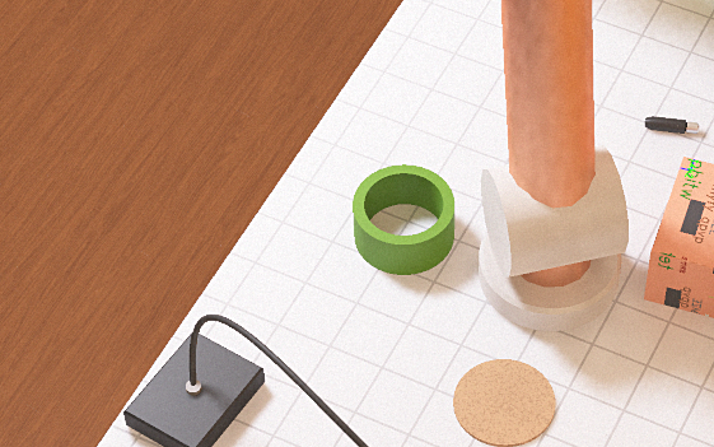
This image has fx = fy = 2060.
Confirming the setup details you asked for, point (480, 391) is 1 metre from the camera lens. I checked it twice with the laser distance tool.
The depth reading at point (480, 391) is 1 metre.
